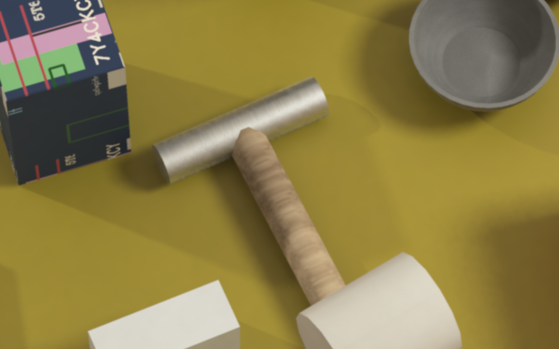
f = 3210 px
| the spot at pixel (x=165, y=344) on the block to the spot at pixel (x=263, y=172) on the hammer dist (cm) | 14 |
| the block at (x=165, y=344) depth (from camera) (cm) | 190 |
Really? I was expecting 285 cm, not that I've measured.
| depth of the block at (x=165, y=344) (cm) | 190 |
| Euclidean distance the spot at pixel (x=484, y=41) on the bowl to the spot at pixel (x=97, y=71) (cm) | 28 |
